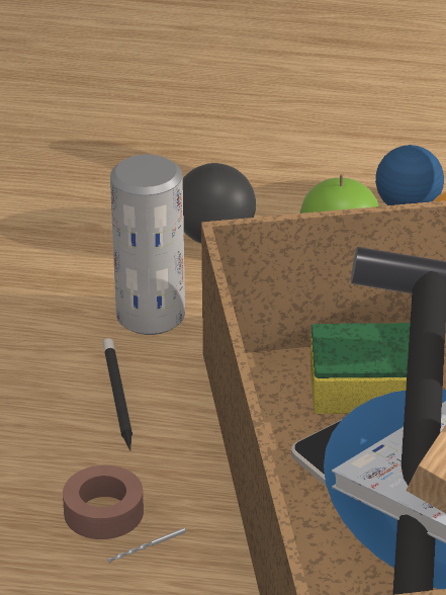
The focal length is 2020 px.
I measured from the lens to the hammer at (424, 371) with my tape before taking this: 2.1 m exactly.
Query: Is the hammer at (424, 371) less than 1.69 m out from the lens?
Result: Nope
